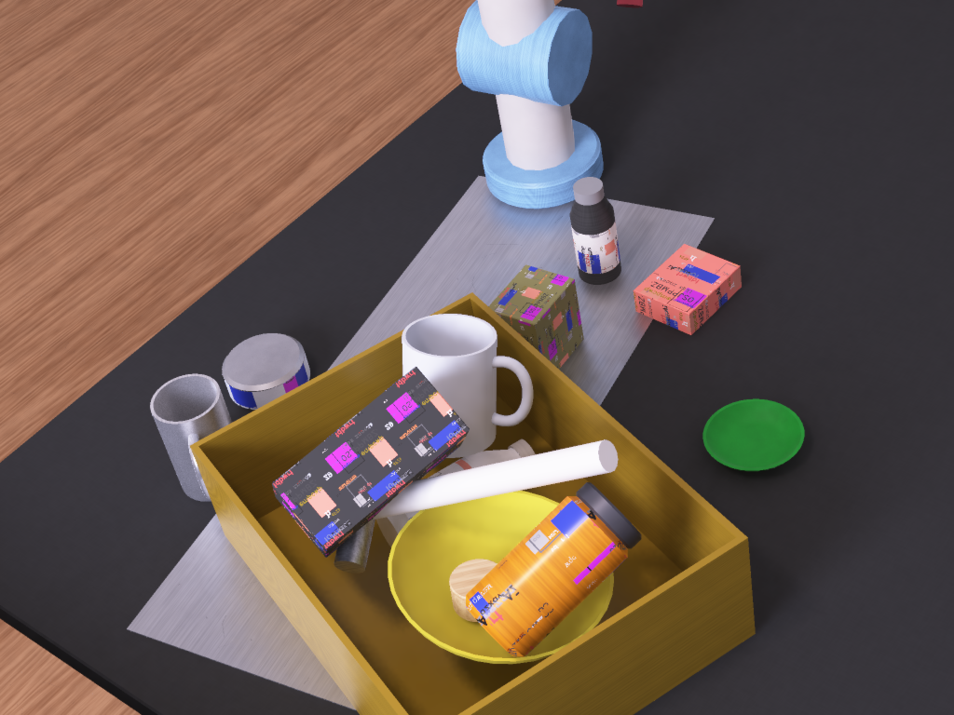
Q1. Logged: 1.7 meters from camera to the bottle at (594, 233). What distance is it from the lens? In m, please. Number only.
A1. 1.7

